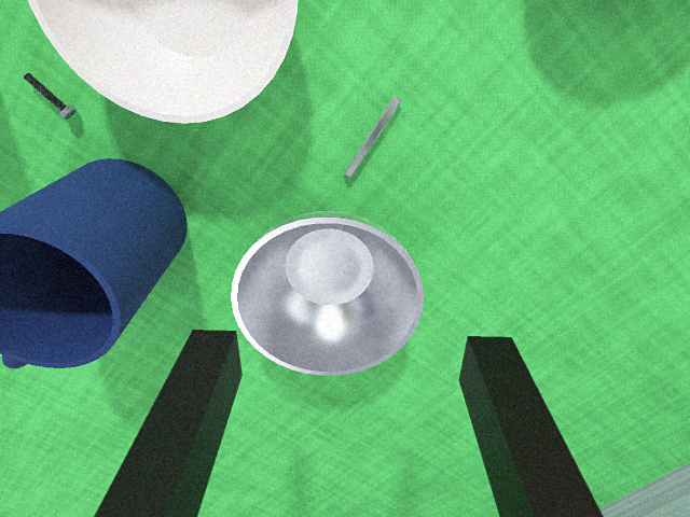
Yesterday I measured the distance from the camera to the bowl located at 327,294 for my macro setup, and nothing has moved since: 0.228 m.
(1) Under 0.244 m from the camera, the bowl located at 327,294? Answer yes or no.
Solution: Yes.
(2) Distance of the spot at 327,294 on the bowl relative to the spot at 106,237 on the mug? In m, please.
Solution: 0.112 m.
